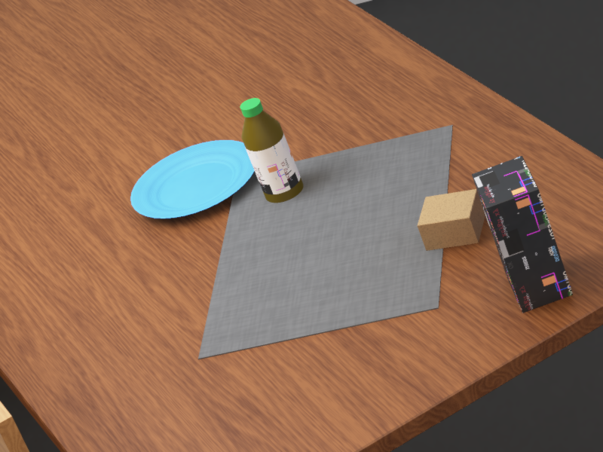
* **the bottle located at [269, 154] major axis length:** 16 cm
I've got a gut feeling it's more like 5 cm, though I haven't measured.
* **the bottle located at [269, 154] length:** 16 cm
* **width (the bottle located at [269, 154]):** 6 cm
